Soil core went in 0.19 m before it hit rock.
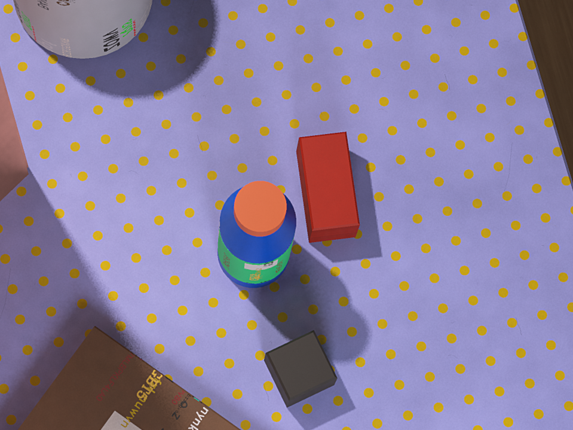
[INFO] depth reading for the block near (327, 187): 1.38 m
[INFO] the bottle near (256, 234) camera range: 1.28 m
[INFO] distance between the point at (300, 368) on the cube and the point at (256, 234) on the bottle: 0.11 m
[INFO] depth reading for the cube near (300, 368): 1.36 m
